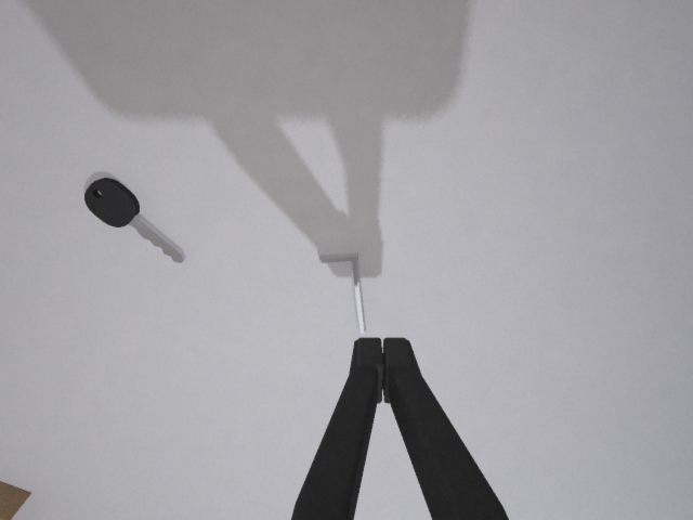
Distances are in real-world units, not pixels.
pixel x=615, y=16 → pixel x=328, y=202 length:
0.12 meters
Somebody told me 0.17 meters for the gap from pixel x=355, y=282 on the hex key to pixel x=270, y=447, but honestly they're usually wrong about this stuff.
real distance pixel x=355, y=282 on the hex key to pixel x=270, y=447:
0.16 meters
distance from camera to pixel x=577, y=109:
0.12 meters
